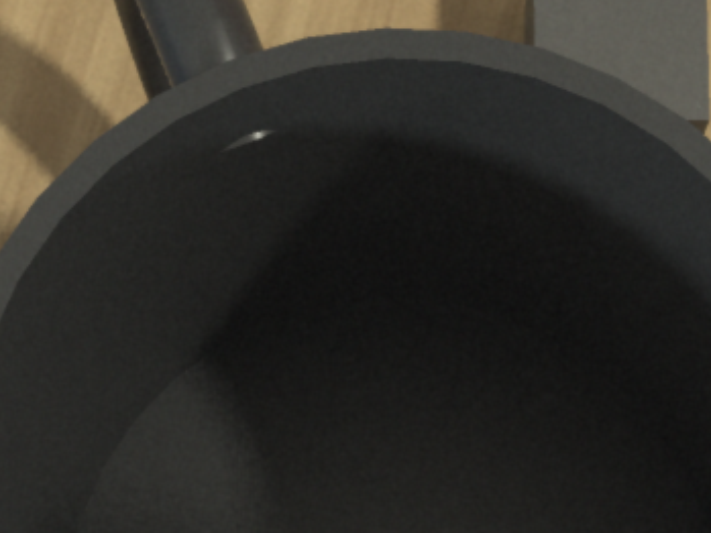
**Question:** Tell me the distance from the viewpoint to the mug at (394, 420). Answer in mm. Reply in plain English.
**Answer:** Roughly 378 mm.

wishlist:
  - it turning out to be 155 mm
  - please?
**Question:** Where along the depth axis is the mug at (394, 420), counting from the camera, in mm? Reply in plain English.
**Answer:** Somewhere near 378 mm.

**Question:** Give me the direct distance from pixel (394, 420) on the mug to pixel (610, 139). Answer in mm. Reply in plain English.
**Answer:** Roughly 93 mm in a straight line.

